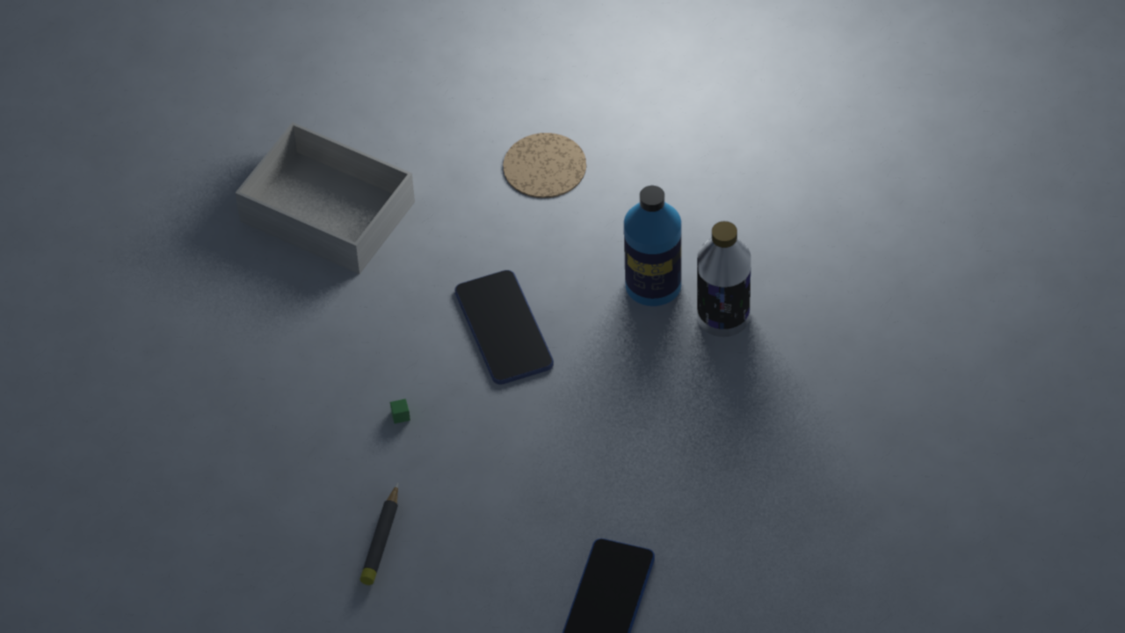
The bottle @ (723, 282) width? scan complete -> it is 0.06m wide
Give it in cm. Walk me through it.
True span = 6.0 cm (your figure)
No estimate is needed, so the answer is 6.0 cm.
